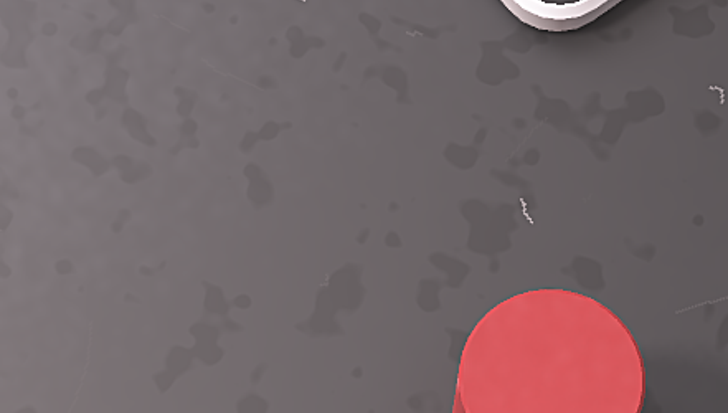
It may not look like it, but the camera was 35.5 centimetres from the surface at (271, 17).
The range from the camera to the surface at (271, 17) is 35.5 centimetres.
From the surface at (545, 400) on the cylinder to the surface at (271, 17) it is 10 centimetres.
